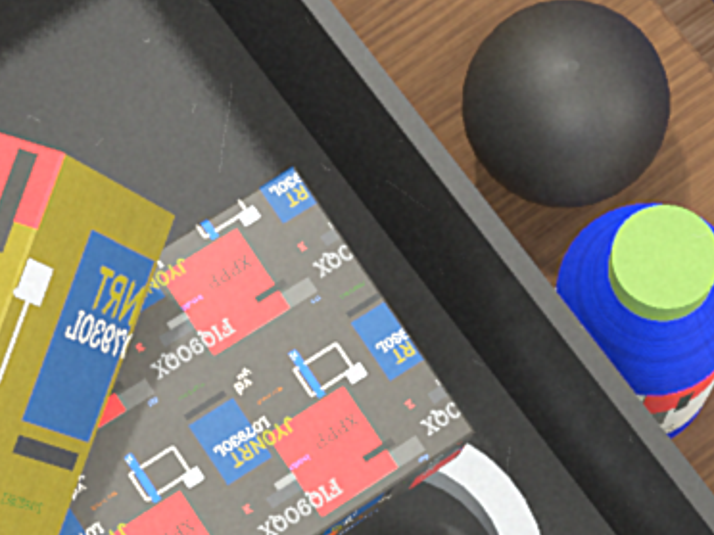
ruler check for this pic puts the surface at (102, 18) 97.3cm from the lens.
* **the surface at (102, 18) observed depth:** 97.3cm
